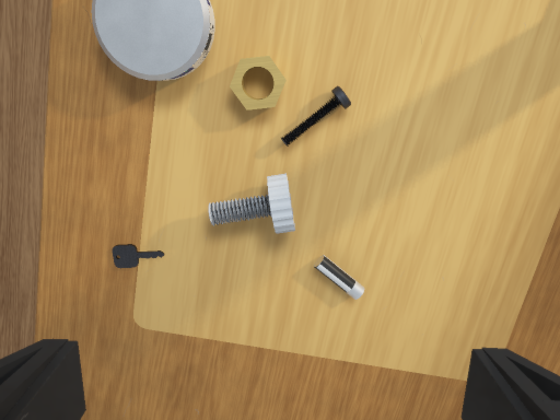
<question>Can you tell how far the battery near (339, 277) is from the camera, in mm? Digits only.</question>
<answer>397</answer>
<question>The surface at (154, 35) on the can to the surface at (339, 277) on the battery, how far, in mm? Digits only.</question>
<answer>247</answer>
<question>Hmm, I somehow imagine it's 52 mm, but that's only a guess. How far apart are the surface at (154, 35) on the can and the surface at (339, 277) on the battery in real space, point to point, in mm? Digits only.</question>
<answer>247</answer>
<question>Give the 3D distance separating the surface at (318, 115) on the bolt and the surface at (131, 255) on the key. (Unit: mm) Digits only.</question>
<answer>208</answer>
